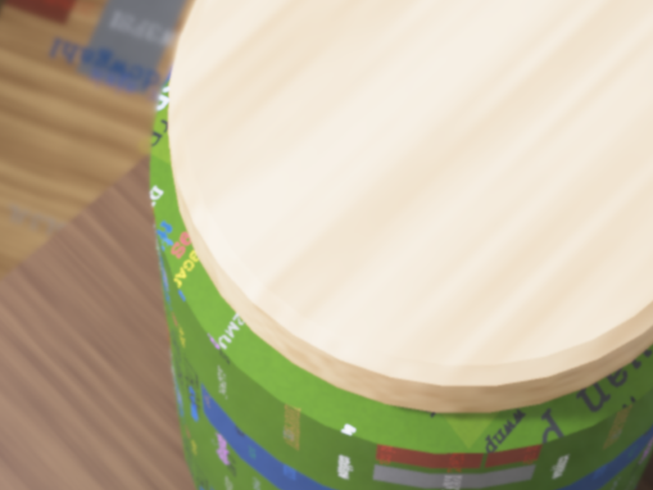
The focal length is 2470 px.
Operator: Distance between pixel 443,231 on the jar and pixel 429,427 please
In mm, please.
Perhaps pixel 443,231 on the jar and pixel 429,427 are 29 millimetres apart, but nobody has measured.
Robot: 27 millimetres
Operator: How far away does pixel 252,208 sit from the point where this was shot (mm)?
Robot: 312 millimetres
